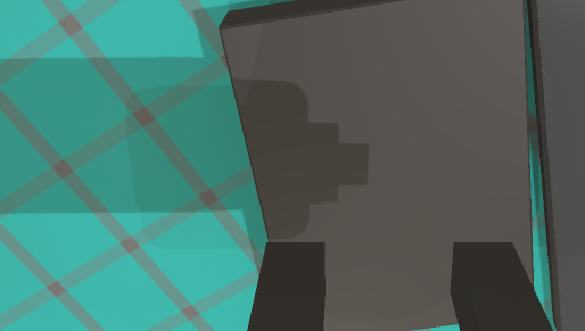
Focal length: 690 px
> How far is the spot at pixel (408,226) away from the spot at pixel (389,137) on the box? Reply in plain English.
0.033 m
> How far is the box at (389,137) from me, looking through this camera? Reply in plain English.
About 0.215 m from the camera.
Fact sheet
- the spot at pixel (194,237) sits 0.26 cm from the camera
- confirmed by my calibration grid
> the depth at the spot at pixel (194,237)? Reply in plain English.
That 0.26 cm doesn't fit this picture. I'd estimate 0.261 m.
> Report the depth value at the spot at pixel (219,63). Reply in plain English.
0.233 m.
